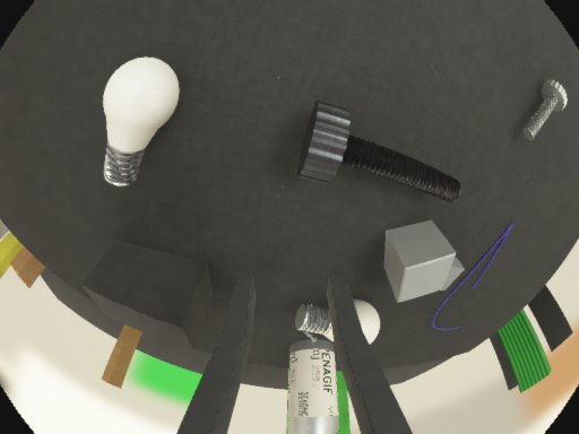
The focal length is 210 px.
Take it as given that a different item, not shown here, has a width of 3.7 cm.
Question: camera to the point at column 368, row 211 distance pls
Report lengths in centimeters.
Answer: 13.7 centimetres

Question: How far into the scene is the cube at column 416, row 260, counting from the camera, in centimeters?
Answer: 11.3 centimetres

